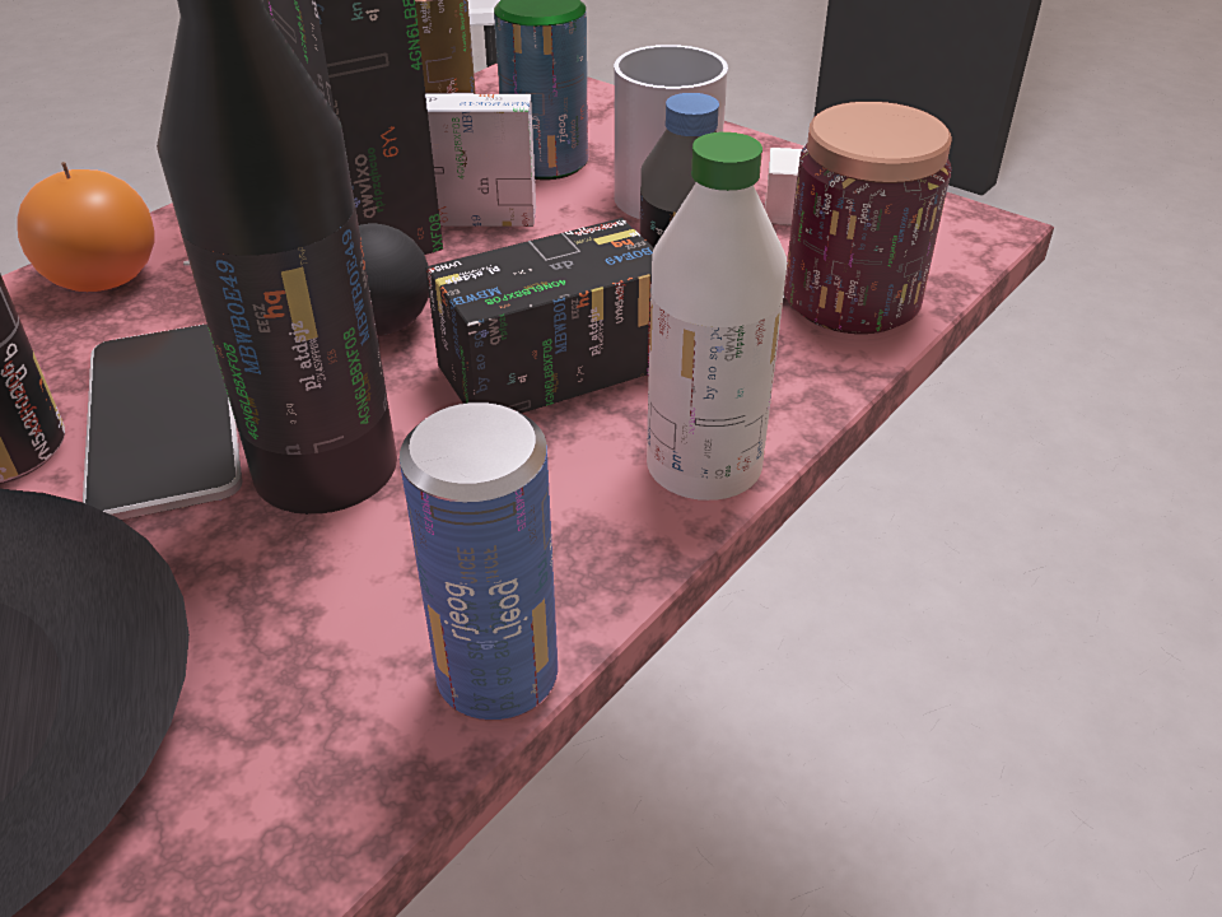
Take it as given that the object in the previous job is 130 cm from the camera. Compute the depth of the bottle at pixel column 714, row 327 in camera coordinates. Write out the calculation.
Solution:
True size ≈ 6.0 cm
Edge pixels: (651, 313), (779, 318)
Apparent size = √((779 - 651)² + (318 - 313)²) = 128 px
Focal length ≈ 1090 px
Depth = focal length · true size / apparent size = 1090 · 6.0 / 128 = 51.1 cm
